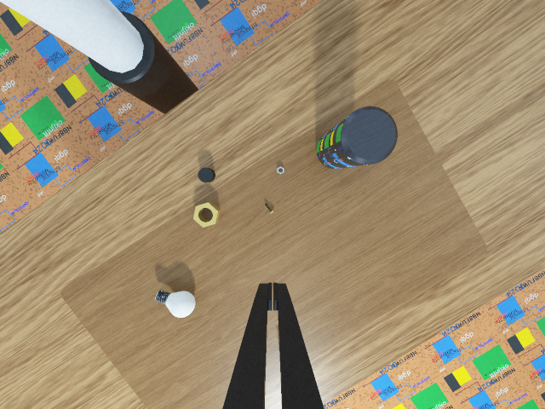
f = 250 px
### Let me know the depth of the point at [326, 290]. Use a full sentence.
The distance between the lens and the point at [326, 290] is 0.385m.

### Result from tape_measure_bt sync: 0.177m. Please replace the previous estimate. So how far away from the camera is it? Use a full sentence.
The distance from the camera to the point at [326, 290] is 0.177m.

